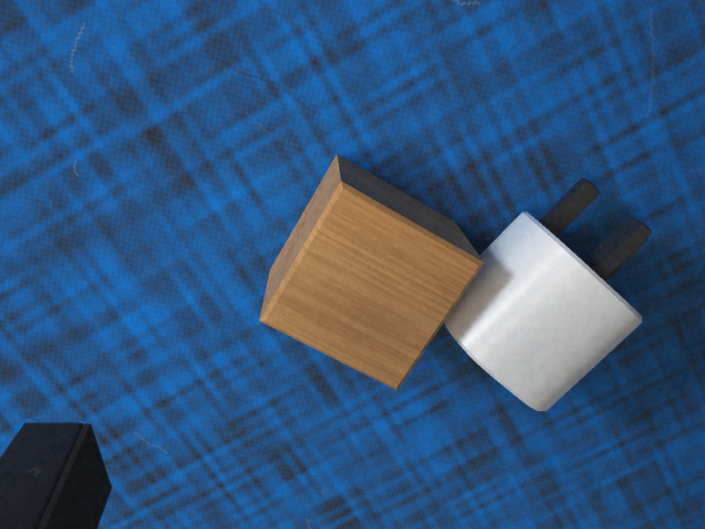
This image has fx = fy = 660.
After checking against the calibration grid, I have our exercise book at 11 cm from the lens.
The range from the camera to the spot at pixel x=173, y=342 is 22.1 cm.
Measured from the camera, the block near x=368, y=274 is 17 cm away.
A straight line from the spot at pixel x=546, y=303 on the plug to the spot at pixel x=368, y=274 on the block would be 4.9 cm long.
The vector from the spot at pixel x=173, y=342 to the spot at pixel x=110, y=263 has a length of 3.3 cm.
